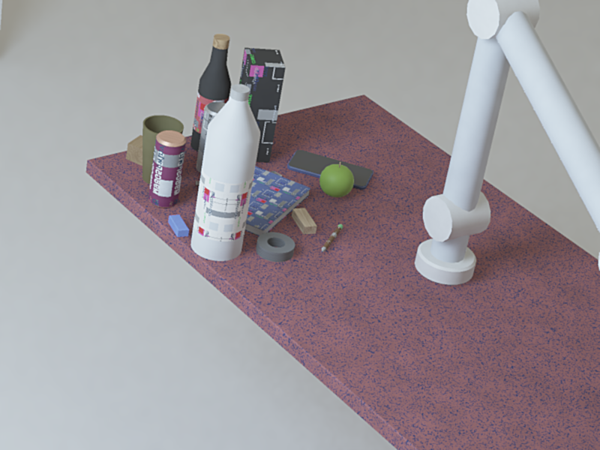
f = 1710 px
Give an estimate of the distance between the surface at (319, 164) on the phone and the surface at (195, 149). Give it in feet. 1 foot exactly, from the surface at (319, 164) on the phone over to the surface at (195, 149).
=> 1 foot.
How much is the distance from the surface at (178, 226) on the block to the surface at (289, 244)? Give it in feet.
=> 0.8 feet.
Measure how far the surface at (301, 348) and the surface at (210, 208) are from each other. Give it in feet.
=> 1.3 feet.
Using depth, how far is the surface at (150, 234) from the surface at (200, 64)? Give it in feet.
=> 4 feet.
